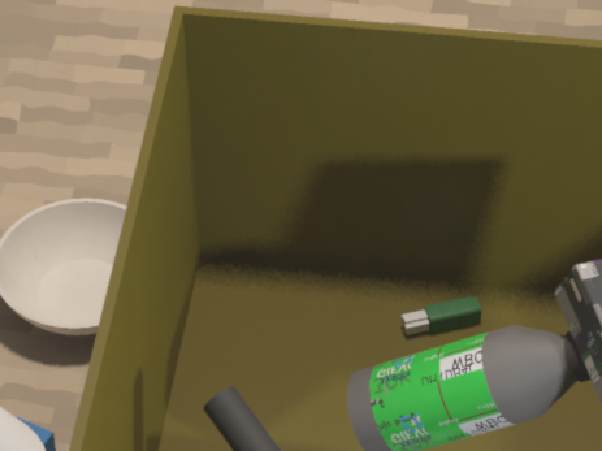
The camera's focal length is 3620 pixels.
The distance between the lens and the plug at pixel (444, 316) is 7.4 ft.
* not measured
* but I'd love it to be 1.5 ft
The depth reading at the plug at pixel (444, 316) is 7.4 ft.
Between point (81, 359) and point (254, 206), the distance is 0.5 ft.
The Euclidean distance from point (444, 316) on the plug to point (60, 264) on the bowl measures 0.8 ft.
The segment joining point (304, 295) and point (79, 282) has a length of 0.5 ft.
